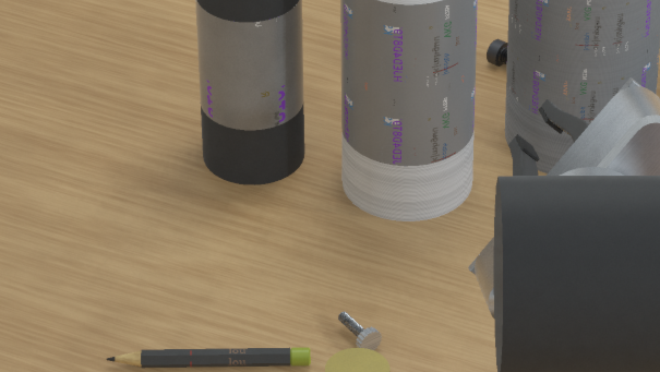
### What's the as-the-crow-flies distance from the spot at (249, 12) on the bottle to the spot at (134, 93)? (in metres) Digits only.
0.17

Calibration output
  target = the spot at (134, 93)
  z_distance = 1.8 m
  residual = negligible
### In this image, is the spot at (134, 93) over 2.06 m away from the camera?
no

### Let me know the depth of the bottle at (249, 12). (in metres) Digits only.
1.65

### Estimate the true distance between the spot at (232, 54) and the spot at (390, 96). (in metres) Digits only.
0.1

